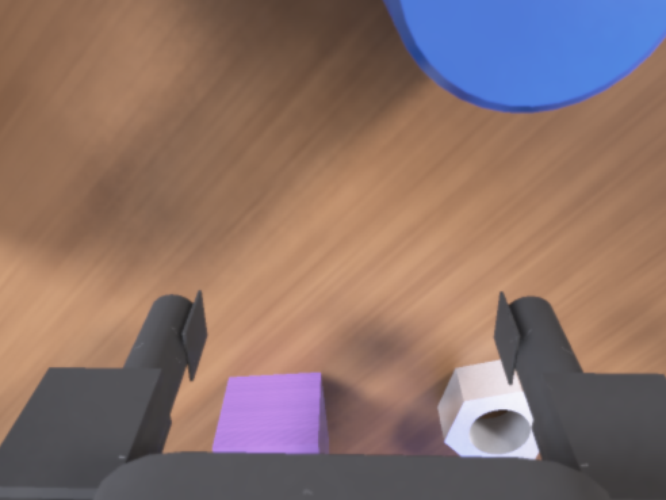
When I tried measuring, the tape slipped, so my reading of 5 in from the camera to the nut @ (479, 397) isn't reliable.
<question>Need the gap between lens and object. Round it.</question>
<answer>6 in</answer>
